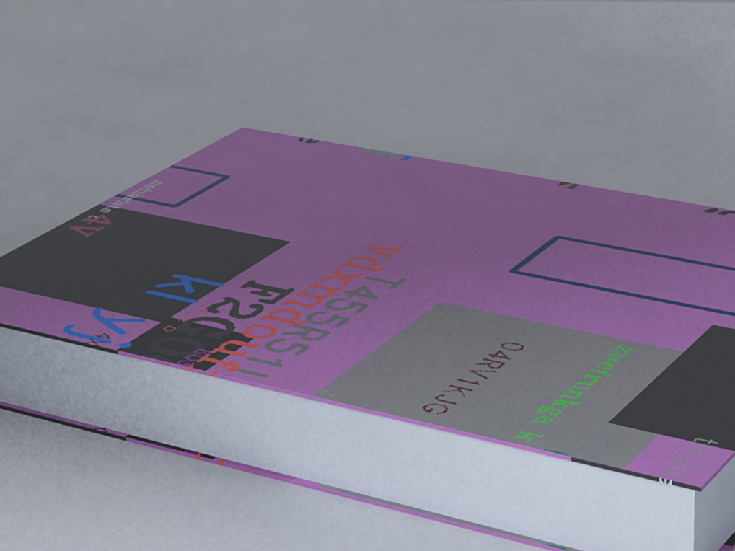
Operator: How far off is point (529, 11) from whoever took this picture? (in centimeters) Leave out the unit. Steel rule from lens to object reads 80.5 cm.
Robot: 80.5
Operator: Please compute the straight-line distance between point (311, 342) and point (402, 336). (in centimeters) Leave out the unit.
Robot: 2
